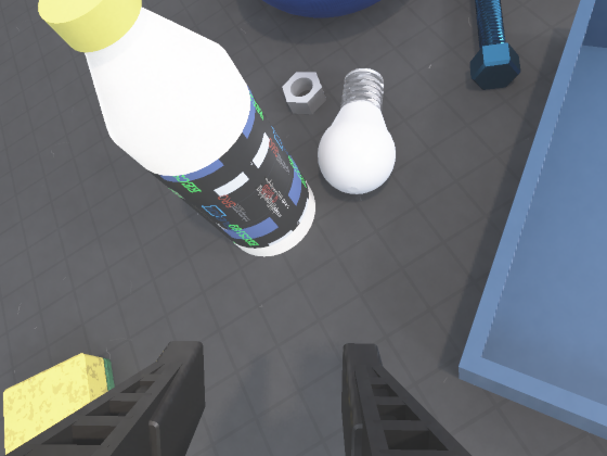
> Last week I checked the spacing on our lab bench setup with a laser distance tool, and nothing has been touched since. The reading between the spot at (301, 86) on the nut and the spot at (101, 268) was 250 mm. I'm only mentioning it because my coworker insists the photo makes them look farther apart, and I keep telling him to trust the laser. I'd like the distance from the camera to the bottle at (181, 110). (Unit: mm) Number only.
237
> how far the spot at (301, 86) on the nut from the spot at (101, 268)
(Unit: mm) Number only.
250
